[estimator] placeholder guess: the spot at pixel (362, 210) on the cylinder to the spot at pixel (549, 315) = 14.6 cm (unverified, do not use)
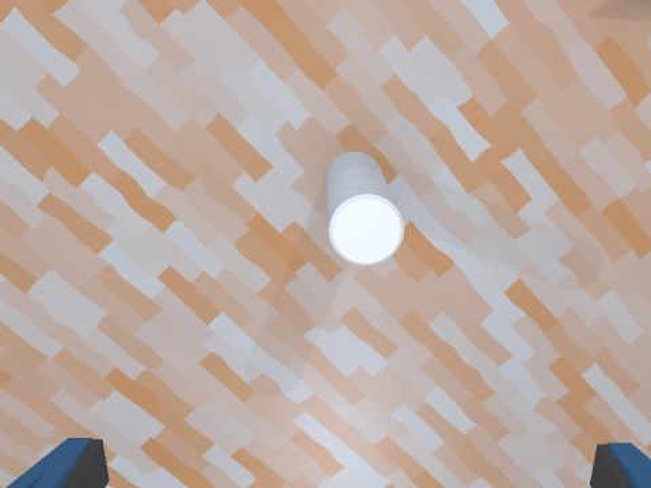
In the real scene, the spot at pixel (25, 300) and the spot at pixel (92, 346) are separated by 4.1 cm, point to point.
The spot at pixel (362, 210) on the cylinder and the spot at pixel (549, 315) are 16.5 cm apart.
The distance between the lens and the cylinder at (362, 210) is 21.5 cm.
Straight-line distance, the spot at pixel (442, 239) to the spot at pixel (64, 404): 22.8 cm.
